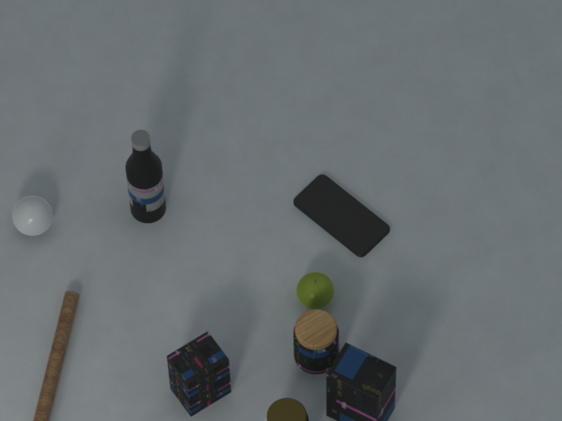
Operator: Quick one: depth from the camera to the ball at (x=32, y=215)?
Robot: 4.96 m
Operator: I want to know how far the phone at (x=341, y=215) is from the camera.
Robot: 5.01 m
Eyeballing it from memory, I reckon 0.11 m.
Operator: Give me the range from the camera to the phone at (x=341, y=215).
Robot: 5.01 m
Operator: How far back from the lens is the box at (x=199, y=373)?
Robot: 4.75 m
